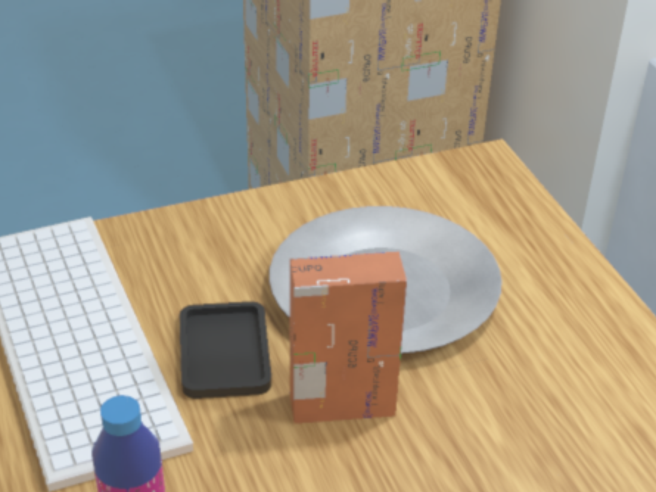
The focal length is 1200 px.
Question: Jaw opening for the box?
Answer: 9.6 cm or so.

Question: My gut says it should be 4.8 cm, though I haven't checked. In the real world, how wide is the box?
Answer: Probably around 9.6 cm.

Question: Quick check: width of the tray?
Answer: Something like 8.3 cm.

